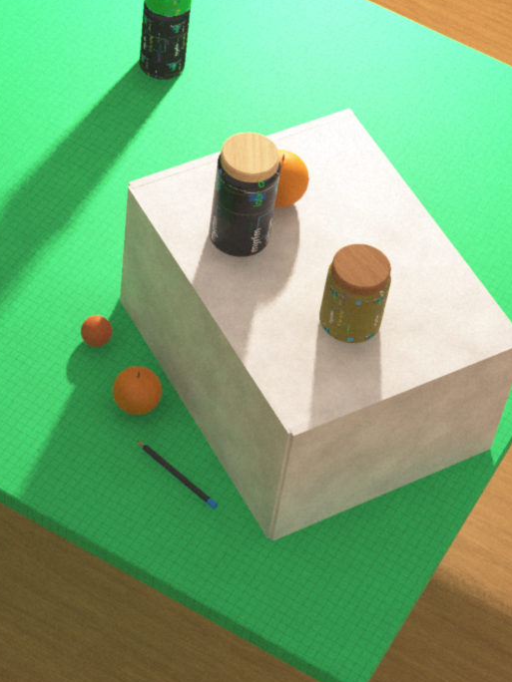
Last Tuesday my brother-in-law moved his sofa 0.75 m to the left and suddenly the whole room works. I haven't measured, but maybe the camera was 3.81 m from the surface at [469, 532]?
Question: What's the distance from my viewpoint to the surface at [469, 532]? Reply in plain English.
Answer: Its depth is about 3.28 m.

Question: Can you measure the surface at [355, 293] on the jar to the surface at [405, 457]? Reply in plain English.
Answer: Straight line: 0.26 m.

